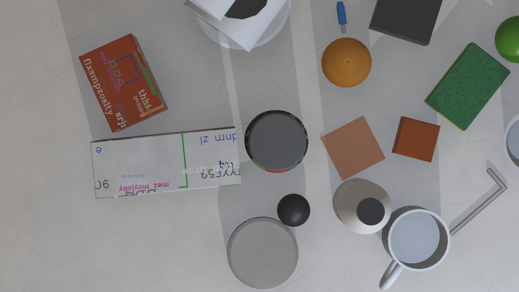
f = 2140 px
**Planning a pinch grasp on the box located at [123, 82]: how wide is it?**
About 0.07 m.

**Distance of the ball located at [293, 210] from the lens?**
About 2.53 m.

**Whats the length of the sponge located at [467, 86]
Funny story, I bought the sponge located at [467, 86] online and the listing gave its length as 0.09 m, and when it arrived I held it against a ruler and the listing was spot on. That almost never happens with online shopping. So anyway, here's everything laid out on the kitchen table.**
0.09 m.

